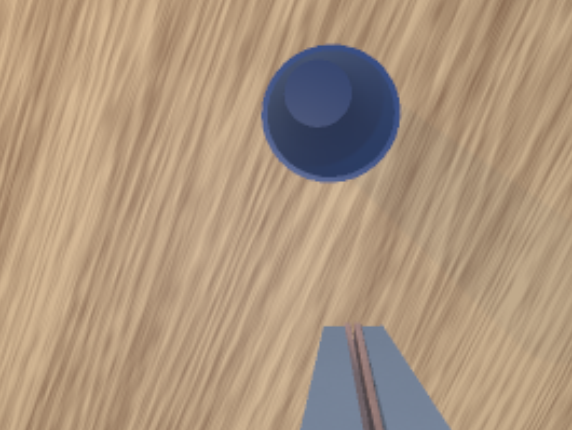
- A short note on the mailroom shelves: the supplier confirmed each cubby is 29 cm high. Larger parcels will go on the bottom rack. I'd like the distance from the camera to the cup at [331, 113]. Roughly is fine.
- around 43 cm
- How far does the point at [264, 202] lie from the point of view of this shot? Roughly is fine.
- around 45 cm
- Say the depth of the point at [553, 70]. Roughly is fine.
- around 42 cm
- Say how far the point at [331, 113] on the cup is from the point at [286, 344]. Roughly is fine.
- around 17 cm
